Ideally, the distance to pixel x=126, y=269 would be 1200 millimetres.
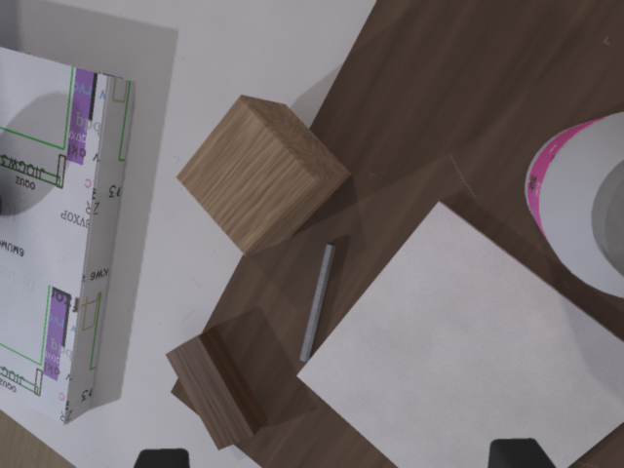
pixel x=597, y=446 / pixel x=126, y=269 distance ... 233 millimetres
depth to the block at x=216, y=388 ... 230 millimetres
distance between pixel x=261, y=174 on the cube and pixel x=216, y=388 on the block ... 115 millimetres
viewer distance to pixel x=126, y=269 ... 259 millimetres
